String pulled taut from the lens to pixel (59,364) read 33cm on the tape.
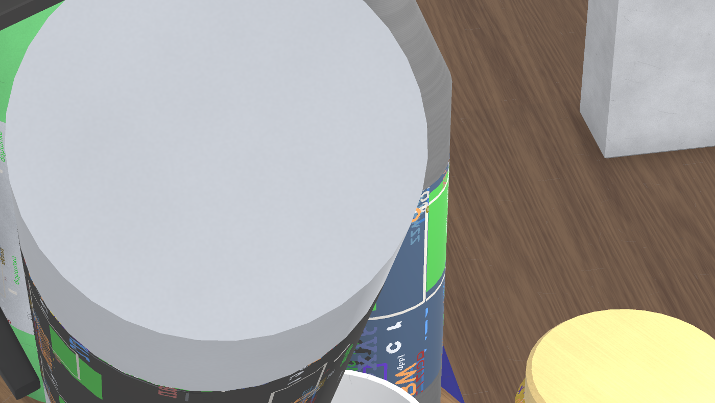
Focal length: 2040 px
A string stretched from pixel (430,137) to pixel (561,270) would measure 104.5cm.
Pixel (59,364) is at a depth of 33cm.
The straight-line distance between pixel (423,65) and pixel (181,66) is 34.4cm.
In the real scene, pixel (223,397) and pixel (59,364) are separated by 3.9cm, point to point.
